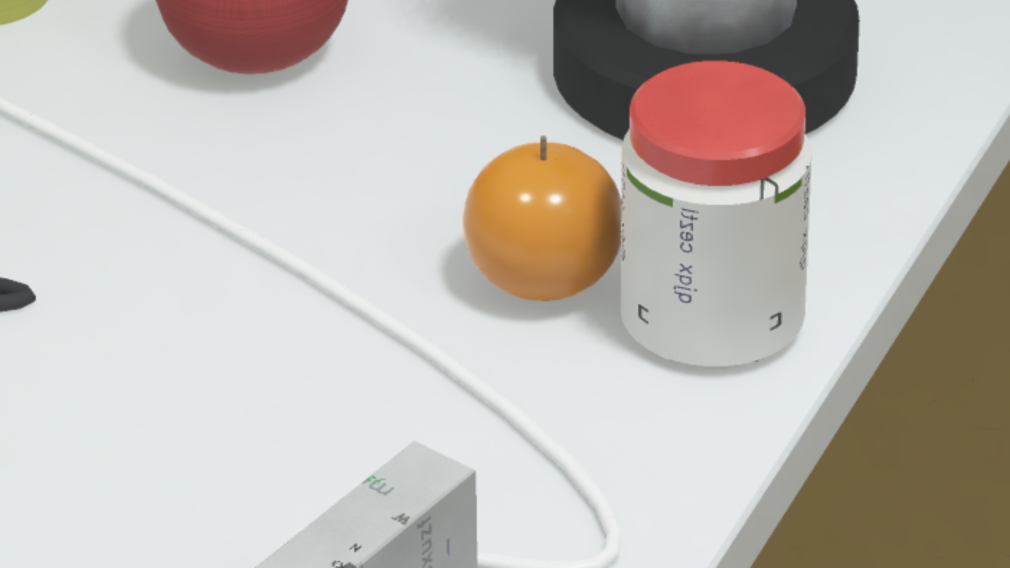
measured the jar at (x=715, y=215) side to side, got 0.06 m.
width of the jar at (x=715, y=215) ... 0.06 m
